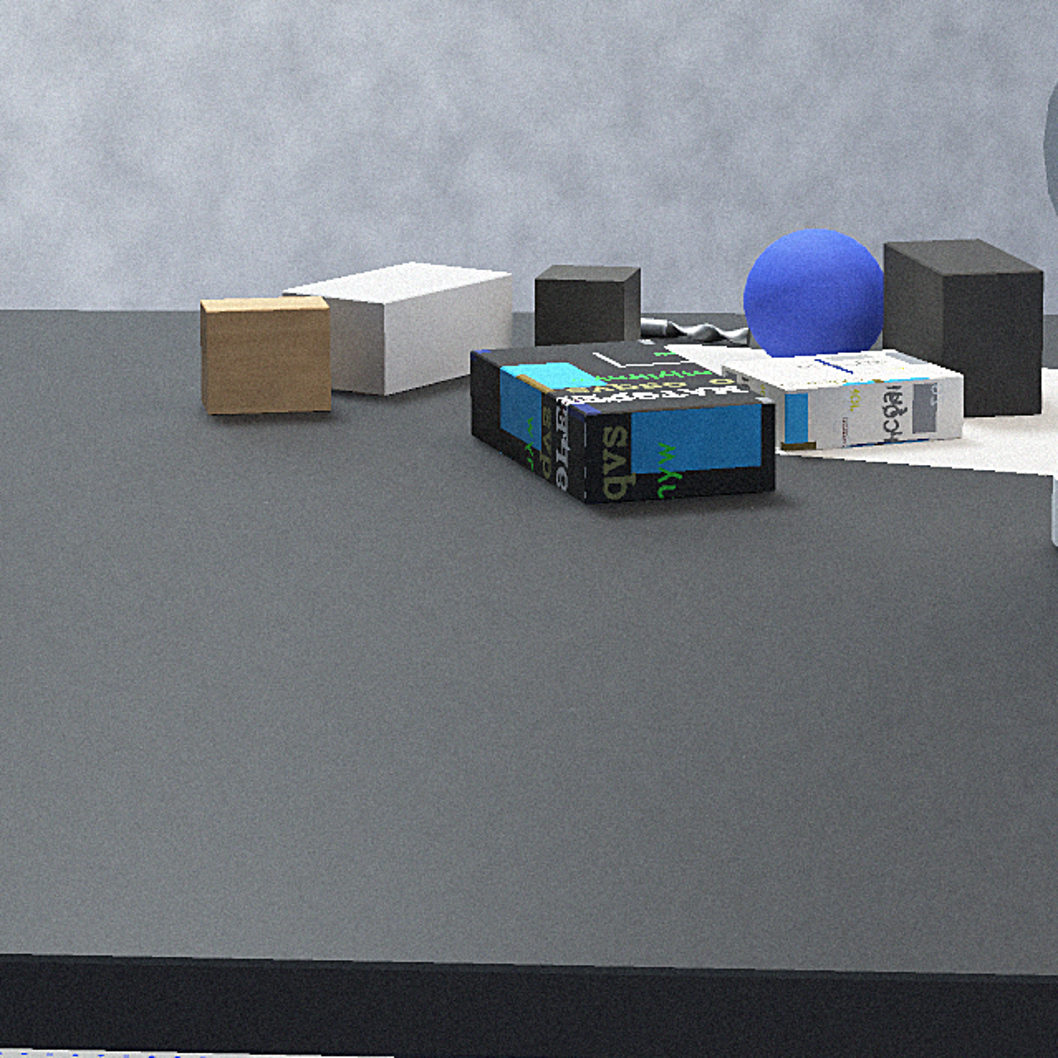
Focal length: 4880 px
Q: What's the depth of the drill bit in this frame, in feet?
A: roughly 8.1 ft
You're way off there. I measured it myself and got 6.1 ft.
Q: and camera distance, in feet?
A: 6.1 ft
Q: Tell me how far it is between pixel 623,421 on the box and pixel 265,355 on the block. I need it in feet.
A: roughly 0.7 ft
